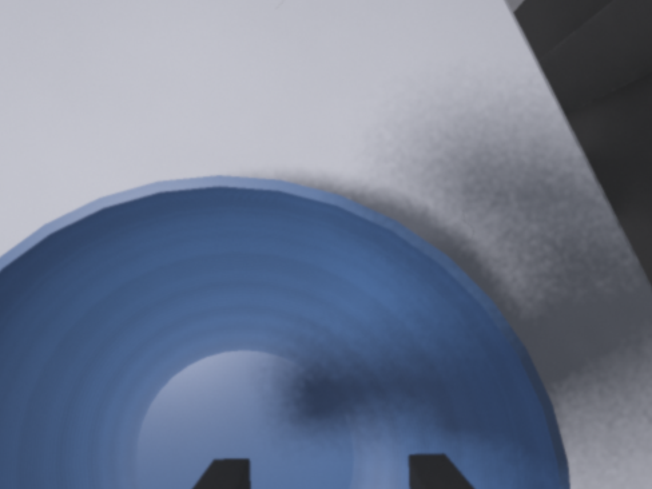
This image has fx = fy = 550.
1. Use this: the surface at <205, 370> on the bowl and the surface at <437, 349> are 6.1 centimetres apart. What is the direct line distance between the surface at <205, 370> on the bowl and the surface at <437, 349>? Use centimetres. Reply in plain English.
From what you told me, 6.1 centimetres.
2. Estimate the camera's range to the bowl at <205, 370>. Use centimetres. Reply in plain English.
It's 14.6 centimetres away.
